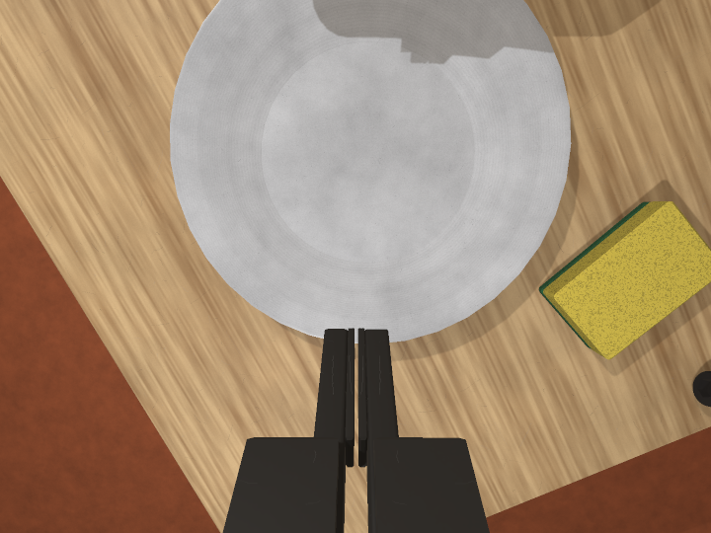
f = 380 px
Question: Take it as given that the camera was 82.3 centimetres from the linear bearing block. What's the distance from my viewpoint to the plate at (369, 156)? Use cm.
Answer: 25.7

